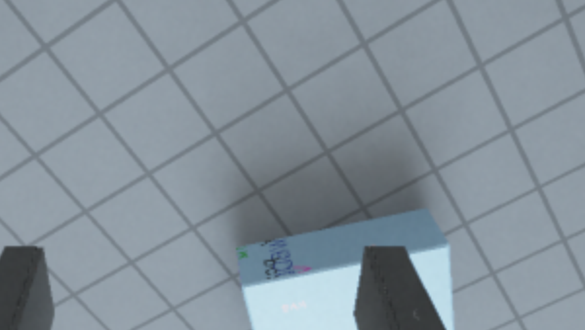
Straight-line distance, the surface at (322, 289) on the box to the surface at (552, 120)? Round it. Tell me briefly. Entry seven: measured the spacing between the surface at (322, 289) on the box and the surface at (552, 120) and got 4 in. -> The stated value is 4 in.
